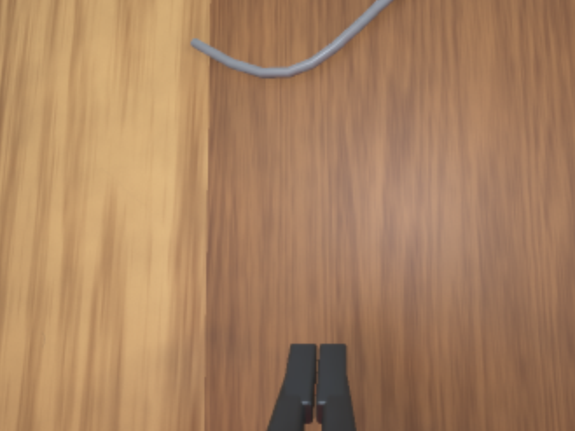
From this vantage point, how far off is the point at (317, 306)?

about 18.8 centimeters

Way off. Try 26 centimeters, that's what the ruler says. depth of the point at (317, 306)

26 centimeters

